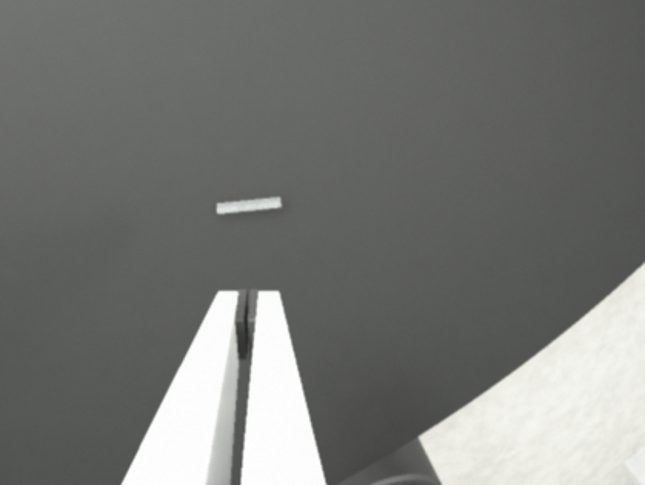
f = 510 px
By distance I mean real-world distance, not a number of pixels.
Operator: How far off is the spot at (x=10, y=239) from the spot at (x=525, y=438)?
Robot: approx 1692 mm
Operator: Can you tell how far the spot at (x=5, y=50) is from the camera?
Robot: I'd estimate 201 mm.
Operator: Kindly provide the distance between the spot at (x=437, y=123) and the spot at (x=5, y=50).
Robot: My estimate is 228 mm.
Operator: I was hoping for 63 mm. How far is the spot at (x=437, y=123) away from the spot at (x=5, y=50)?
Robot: Straight line: 228 mm.
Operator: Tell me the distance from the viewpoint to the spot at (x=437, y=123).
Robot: It's roughly 263 mm from the lens.
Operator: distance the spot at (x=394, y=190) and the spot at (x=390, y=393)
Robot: About 143 mm apart.
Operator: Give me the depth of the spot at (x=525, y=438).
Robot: It's roughly 1536 mm from the lens.
